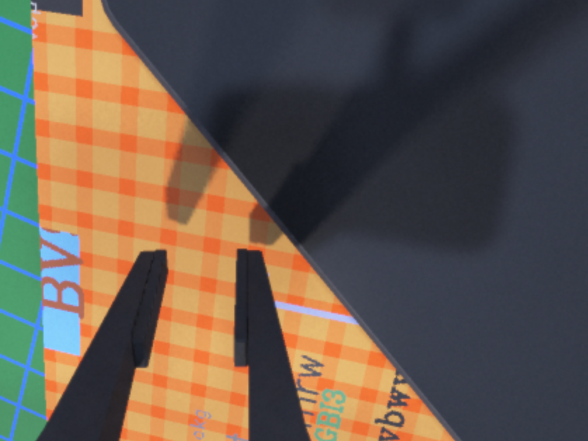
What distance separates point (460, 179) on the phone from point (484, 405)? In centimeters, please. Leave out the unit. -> 5.1
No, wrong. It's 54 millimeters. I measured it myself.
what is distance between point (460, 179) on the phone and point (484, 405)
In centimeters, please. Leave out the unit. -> 5.4
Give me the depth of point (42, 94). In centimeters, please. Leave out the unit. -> 13.2
